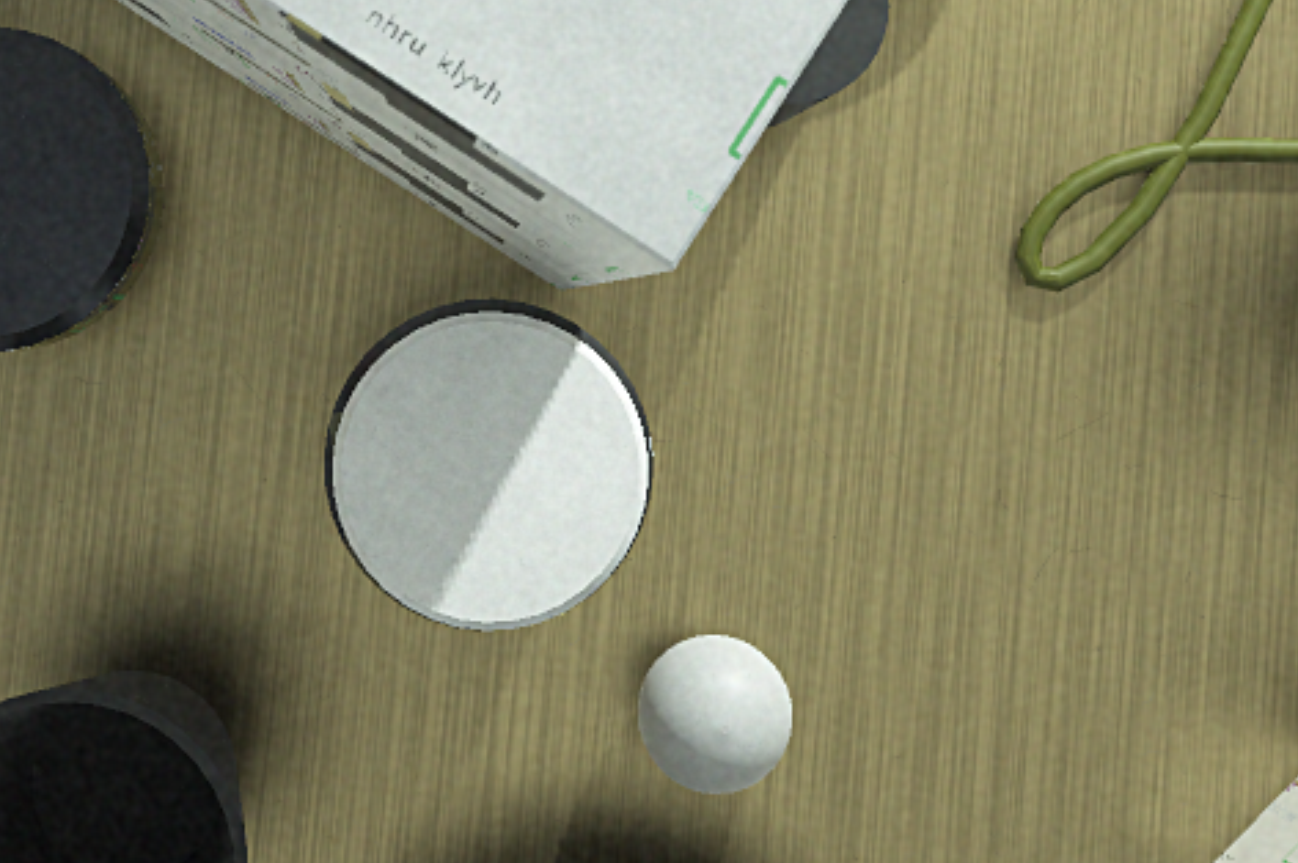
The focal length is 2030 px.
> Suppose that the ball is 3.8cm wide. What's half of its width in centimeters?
That comes to 1.9cm.
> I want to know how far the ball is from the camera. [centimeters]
The range from the camera to the ball is 50.9cm.
